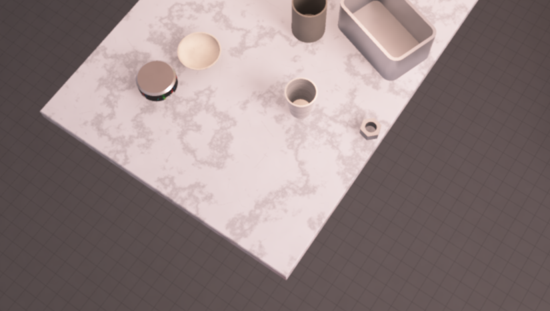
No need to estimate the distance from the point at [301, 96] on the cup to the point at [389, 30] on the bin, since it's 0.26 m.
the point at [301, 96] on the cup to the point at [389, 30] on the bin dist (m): 0.26
